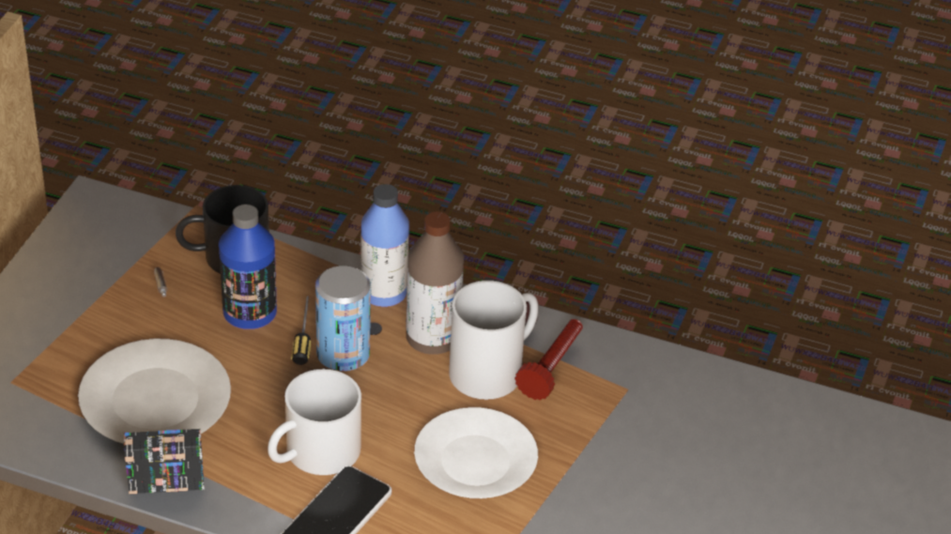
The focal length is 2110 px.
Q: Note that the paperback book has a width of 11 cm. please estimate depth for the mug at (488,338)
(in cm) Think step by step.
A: Actual span ≈ 8.9 cm
Opposite edges: (452, 329), (522, 350)
Apparent span = √((522 - 452)² + (350 - 329)²) = 73 px
Depth = focal length × actual span / apparent span = 2110 × 8.9 / 73 = 257.2 cm
